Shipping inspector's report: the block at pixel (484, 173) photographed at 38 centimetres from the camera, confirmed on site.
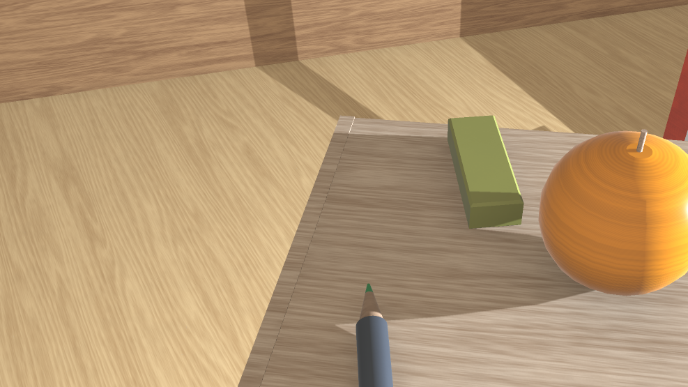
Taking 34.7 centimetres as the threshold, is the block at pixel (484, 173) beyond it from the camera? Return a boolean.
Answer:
true
